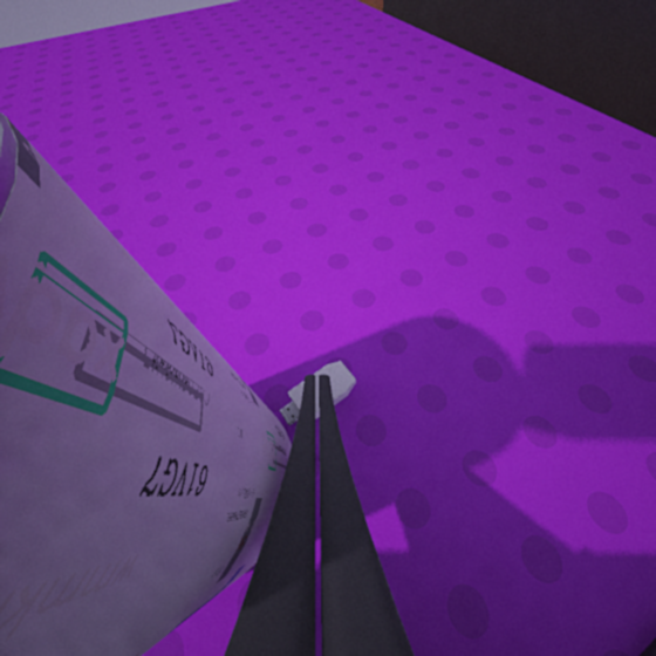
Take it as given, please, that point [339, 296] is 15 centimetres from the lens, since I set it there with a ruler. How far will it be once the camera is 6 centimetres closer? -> 9 centimetres
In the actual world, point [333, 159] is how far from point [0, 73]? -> 46 centimetres
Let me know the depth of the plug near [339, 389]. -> 12 centimetres
